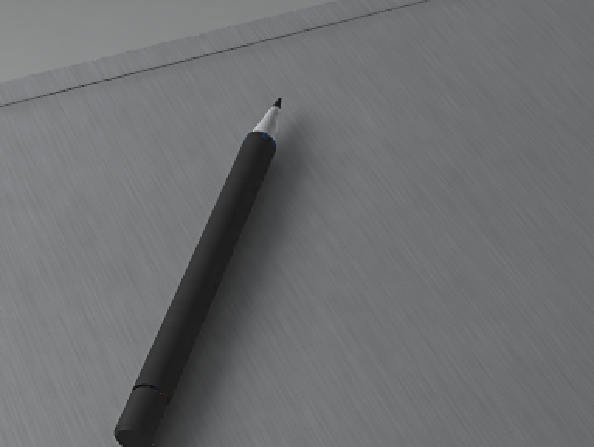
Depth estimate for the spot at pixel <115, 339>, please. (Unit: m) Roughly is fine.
The depth is 0.41 metres.
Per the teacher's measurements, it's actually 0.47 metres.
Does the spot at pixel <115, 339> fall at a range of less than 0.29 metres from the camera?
no
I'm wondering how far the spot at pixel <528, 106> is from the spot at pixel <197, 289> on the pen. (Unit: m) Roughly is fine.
0.15 metres
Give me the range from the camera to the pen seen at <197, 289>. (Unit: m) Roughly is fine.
That's 0.47 metres.
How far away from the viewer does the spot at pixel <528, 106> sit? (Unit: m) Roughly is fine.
It's 0.55 metres away.
